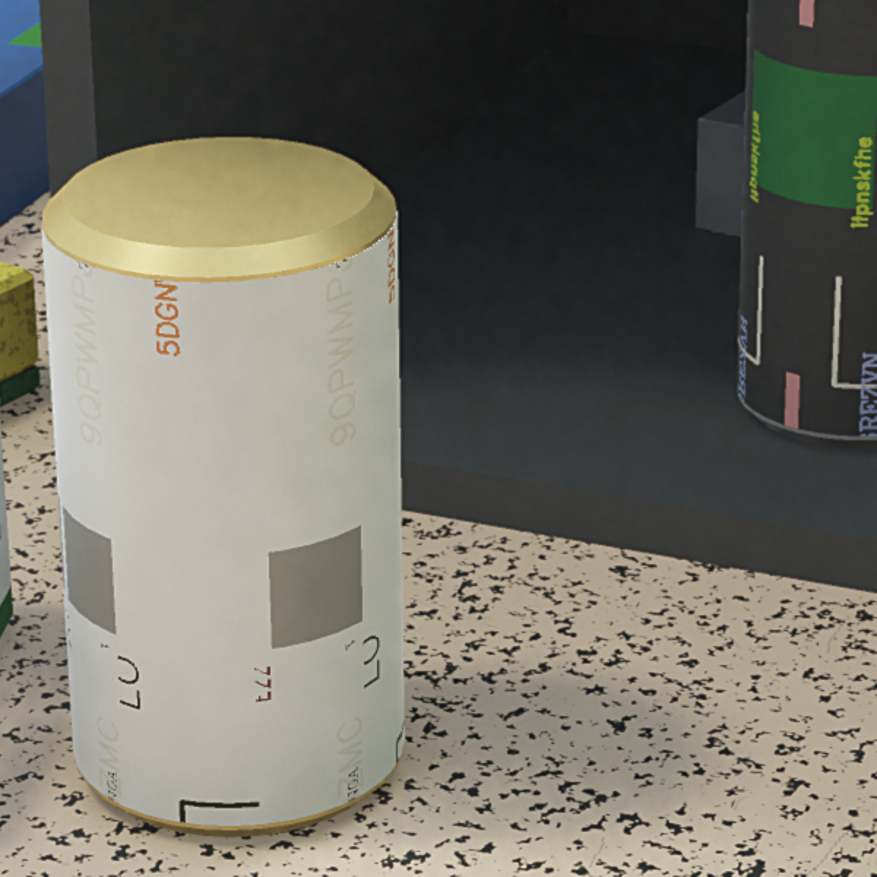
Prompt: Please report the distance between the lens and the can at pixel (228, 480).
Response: The can at pixel (228, 480) sits about 63.5 cm away.

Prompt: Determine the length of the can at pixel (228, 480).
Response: That's around 13.4 cm.

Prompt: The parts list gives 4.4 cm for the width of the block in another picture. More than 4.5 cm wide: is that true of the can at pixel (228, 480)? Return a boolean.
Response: True

